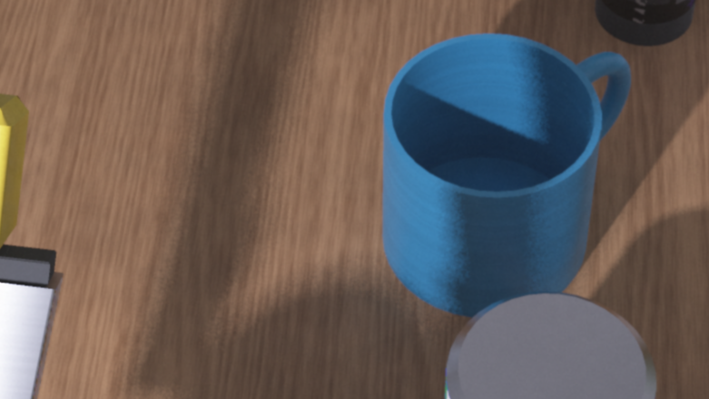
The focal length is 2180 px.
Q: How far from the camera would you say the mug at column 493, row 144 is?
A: 955 millimetres
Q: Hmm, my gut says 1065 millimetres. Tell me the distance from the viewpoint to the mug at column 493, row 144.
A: 955 millimetres
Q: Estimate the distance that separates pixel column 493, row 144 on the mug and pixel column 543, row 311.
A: 188 millimetres
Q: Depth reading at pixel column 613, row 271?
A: 928 millimetres
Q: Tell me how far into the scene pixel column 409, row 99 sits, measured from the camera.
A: 908 millimetres
